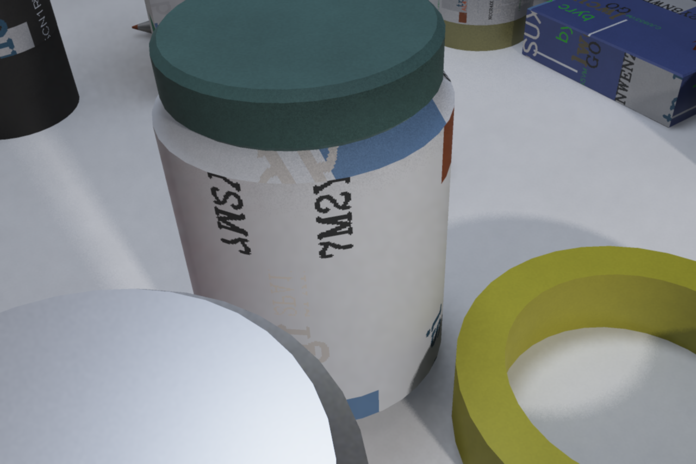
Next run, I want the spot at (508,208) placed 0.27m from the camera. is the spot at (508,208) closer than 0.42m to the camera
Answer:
Yes.
